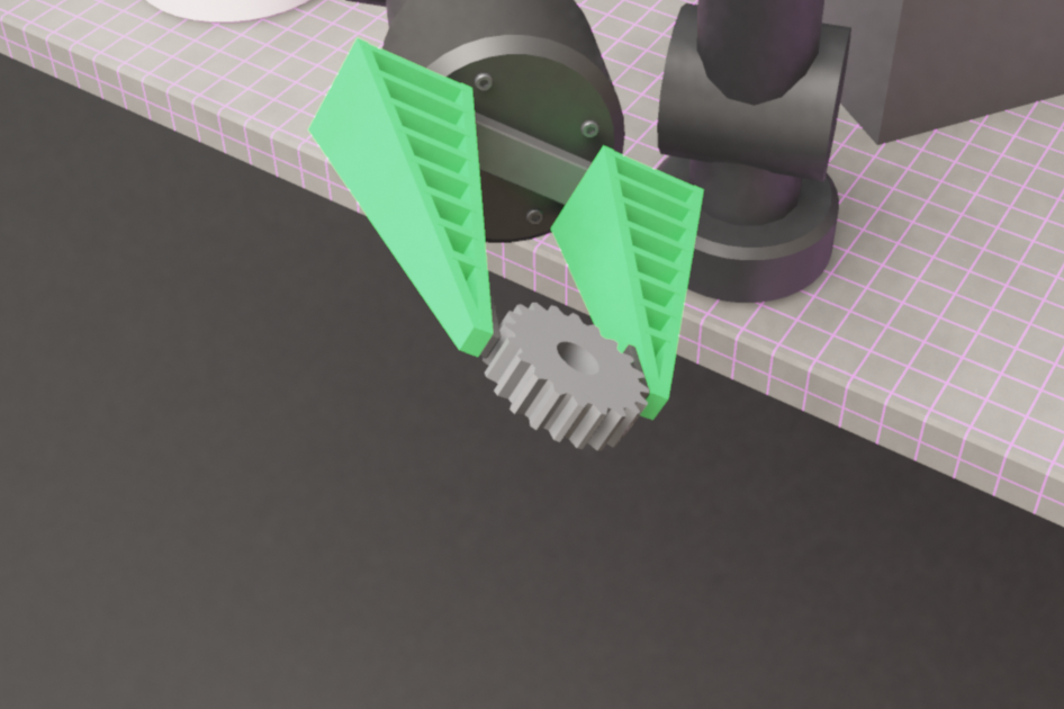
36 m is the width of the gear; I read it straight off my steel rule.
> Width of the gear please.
36 m can't be right. It looks like about 36 mm.
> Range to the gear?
336 mm
